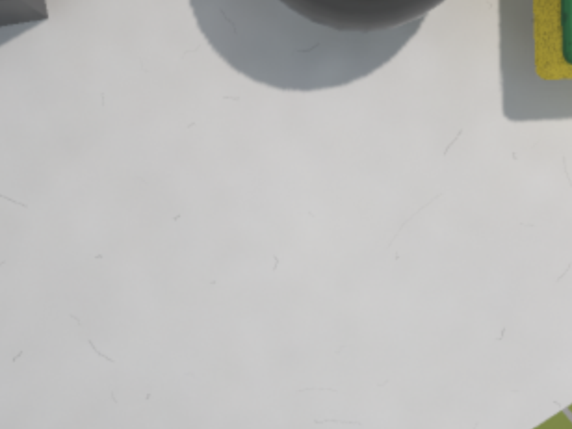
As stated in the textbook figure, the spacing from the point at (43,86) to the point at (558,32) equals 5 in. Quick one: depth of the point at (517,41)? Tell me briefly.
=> Measured from the camera, the point at (517,41) is 10 in away.
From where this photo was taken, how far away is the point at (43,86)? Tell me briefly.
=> Measured from the camera, the point at (43,86) is 10 in away.
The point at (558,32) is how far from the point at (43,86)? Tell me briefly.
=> The distance from the point at (43,86) to the point at (558,32) is 5 in.
